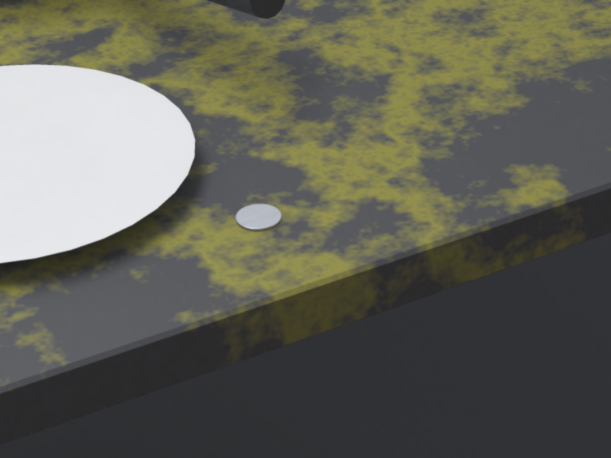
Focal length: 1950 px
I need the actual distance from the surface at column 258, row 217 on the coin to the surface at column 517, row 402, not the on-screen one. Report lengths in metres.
roughly 1.353m
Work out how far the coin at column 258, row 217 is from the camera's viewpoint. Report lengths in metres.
roughly 0.93m
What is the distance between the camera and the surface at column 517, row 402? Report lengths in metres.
roughly 2.24m
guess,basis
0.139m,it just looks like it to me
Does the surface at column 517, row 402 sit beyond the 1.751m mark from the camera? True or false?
true
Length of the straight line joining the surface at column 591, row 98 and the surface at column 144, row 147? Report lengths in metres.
roughly 0.237m
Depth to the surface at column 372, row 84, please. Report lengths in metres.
roughly 1.041m
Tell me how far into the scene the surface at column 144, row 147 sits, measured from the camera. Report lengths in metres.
roughly 0.972m
